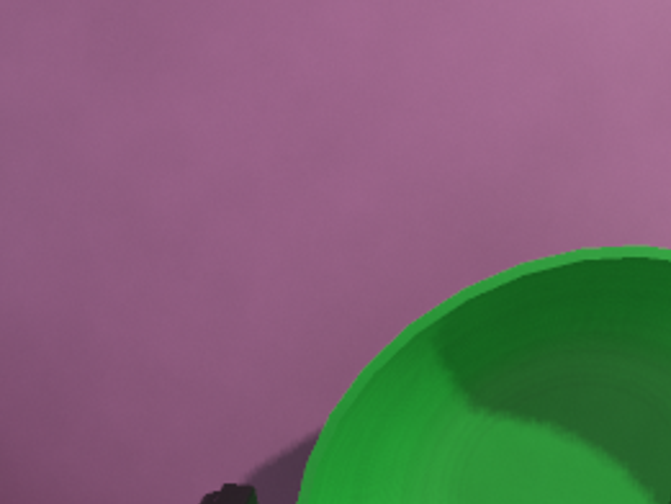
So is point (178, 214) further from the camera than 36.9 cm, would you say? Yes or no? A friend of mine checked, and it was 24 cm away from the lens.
no
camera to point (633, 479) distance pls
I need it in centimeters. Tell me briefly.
The camera is 22.5 cm from point (633, 479).
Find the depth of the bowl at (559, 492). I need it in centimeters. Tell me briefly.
Depth: 23 cm.
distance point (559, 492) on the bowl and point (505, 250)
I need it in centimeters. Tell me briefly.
Straight line: 9.9 cm.
